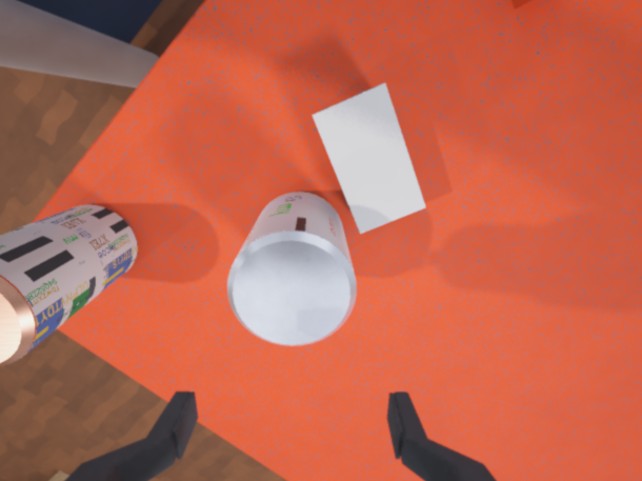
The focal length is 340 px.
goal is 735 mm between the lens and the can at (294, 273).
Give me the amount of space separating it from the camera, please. The can at (294, 273) sits 189 mm from the camera.
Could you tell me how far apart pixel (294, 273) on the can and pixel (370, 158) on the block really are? The segment joining pixel (294, 273) on the can and pixel (370, 158) on the block has a length of 95 mm.
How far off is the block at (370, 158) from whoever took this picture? The block at (370, 158) is at a depth of 226 mm.
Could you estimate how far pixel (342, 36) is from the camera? The scene depth at pixel (342, 36) is 246 mm.
